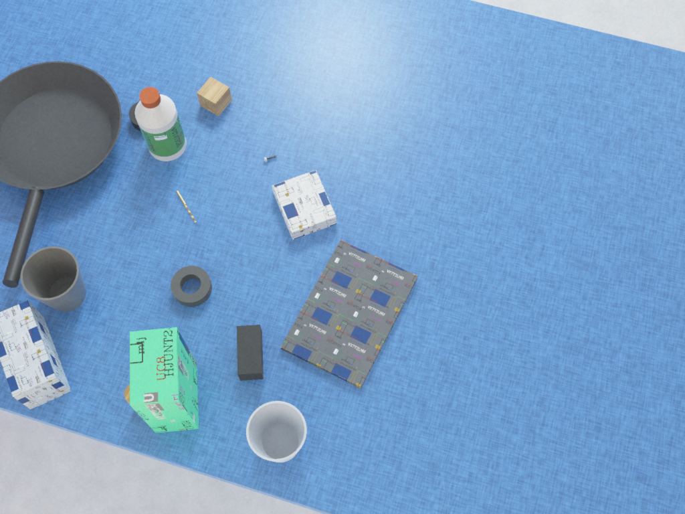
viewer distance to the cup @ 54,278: 1.38 metres.
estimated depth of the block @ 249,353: 1.31 metres.
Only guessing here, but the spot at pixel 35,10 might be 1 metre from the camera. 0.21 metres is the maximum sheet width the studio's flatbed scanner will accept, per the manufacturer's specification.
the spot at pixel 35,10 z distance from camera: 1.59 metres.
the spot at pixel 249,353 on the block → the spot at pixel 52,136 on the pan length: 0.51 metres.
